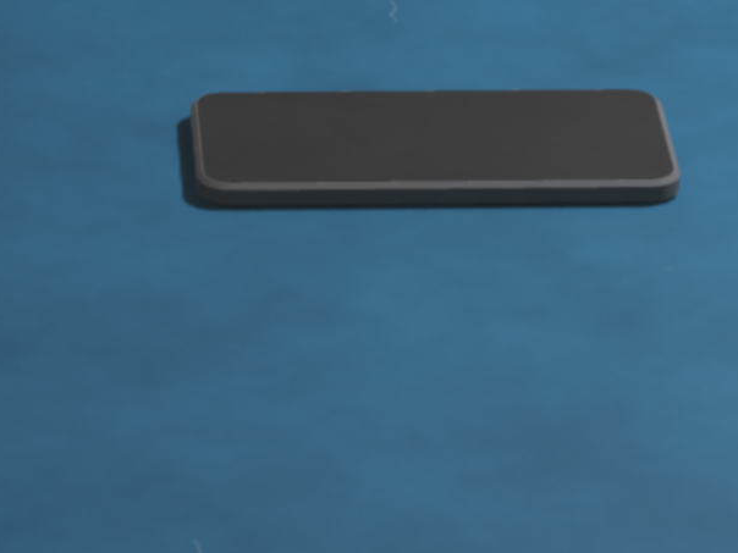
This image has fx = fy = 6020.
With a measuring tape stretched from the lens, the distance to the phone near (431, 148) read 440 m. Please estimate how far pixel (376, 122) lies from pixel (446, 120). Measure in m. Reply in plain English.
About 0.02 m.
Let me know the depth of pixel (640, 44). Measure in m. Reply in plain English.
It's about 1.95 m away.
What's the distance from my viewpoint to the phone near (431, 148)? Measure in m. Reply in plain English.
Roughly 1.86 m. The 440 m figure must have the wrong number or unit.
